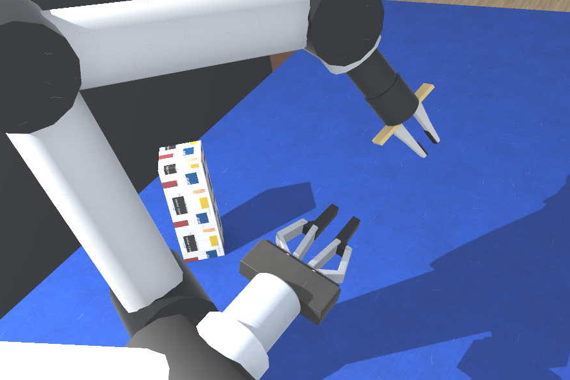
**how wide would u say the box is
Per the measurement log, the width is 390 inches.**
Roughly 3 inches. The 390 inches figure must have the wrong number or unit.

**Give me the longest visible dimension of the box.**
approximately 8 inches

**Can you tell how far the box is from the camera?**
approximately 43 inches

